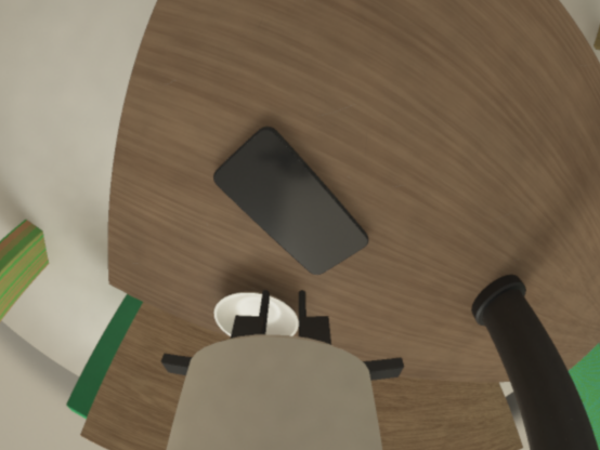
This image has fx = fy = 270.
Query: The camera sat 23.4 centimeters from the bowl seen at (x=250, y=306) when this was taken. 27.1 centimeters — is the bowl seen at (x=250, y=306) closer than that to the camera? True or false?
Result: true
